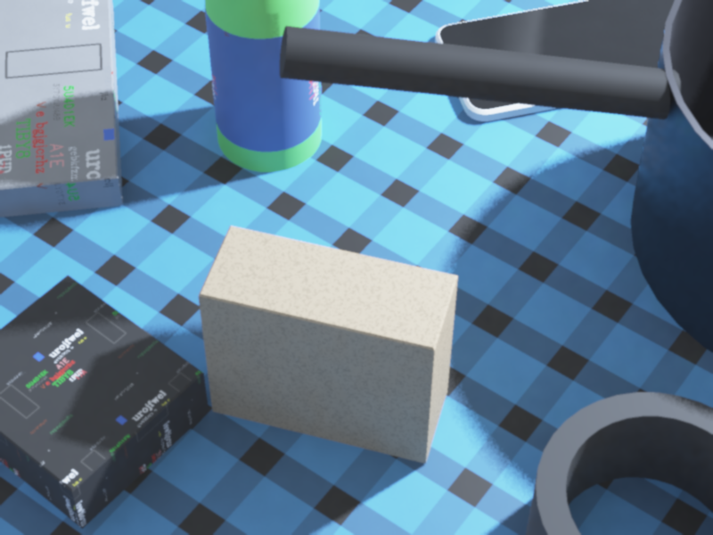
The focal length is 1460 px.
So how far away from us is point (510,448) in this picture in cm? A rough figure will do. Around 65 centimeters.
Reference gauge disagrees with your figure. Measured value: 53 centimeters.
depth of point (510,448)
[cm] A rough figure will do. I'll go with the given 53 centimeters.
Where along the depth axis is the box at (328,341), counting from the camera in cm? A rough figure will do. Depth: 49 centimeters.
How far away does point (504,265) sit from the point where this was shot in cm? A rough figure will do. 58 centimeters.
